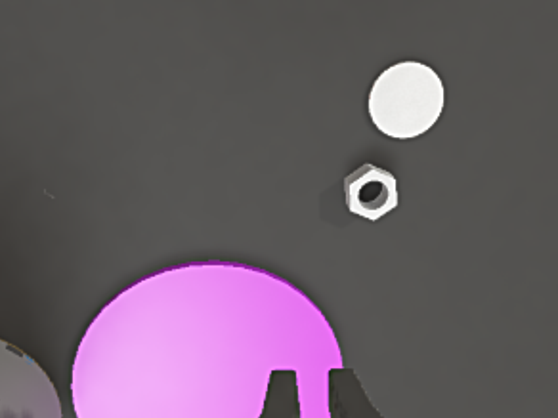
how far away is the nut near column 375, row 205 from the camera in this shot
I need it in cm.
25.6
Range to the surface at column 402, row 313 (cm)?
27.8
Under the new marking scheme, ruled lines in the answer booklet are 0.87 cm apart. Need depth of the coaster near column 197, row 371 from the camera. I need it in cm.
27.1
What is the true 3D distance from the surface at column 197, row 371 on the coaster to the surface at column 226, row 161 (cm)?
8.2
